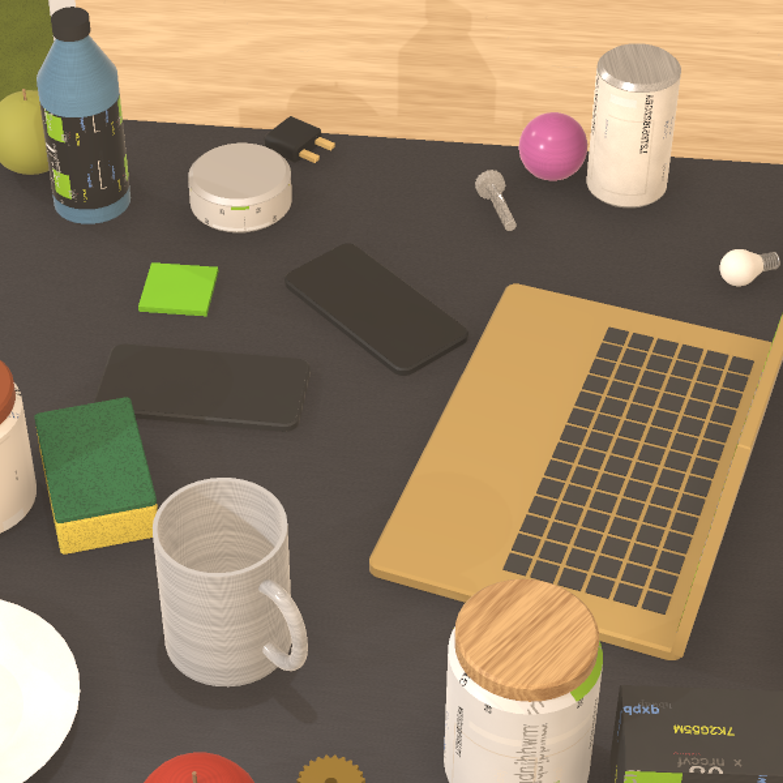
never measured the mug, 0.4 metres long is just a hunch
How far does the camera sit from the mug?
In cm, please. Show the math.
Actual size ≈ 13.5 cm
Edge pixels: (208, 479), (243, 684)
Size in the image = √((243 − 208)² + (684 − 479)²) = 208 px
Focal length ≈ 1970 px
Distance from the camera = focal length × actual size / size in the image = 1970 × 13.5 / 208 = 127.9 cm
